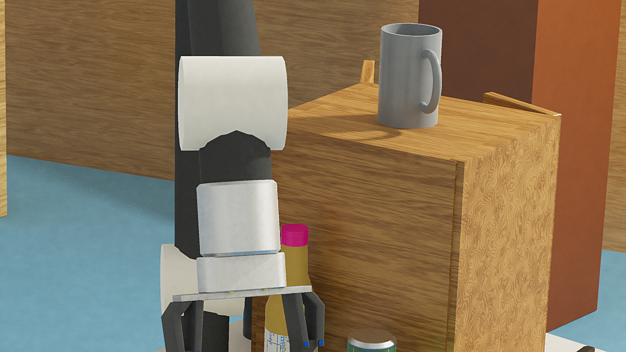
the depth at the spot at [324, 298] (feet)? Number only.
7.3
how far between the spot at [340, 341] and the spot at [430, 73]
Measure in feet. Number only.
1
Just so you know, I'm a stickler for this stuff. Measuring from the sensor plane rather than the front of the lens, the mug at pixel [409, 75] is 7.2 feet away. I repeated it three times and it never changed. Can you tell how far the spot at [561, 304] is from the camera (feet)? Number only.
15.2
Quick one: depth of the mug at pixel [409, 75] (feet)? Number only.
7.2
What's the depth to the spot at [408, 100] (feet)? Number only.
7.2
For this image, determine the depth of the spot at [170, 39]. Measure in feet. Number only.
18.3
